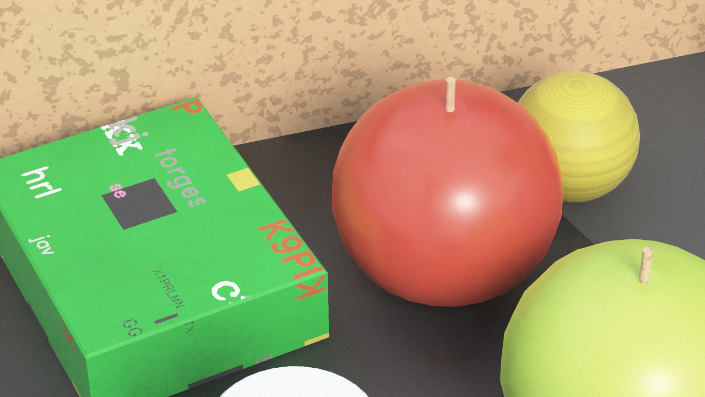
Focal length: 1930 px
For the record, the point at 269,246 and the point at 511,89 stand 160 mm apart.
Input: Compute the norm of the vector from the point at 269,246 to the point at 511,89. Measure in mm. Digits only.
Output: 160
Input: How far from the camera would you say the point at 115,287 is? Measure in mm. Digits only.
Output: 637
